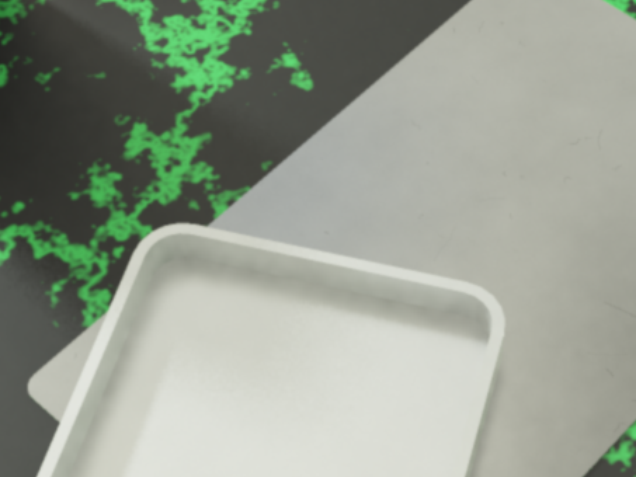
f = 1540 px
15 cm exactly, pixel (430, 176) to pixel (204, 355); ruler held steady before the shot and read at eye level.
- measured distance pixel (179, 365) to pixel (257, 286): 5.5 cm
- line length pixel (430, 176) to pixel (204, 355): 15 cm
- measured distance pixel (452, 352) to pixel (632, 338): 8.4 cm
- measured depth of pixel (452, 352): 71 cm
